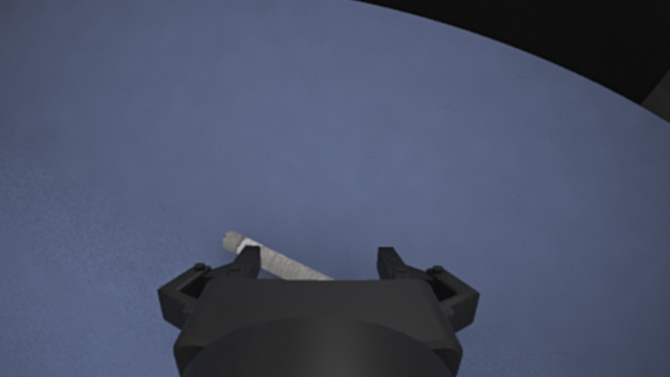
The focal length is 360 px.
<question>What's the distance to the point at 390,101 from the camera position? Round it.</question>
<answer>About 24 cm.</answer>
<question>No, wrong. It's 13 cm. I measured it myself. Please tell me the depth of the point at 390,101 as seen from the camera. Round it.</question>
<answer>13 cm.</answer>
